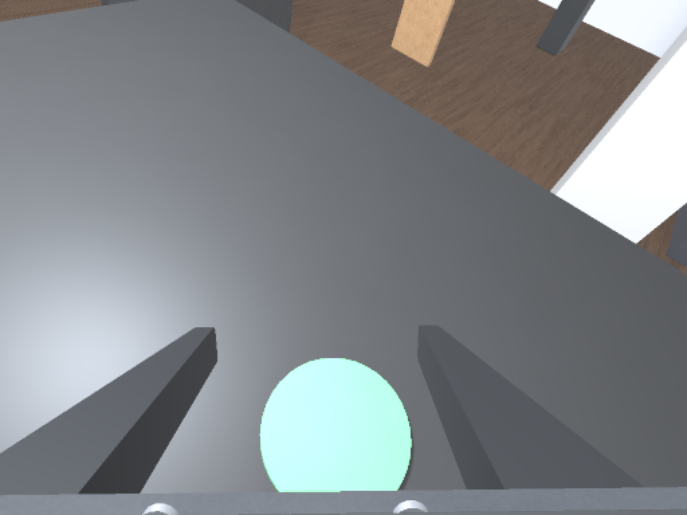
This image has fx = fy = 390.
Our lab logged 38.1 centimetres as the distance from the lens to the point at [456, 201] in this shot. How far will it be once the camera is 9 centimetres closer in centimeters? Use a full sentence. Going by the figure you gave, it's 29.1 centimetres.
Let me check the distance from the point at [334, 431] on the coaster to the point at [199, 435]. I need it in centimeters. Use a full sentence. The segment joining the point at [334, 431] on the coaster and the point at [199, 435] has a length of 7.4 centimetres.
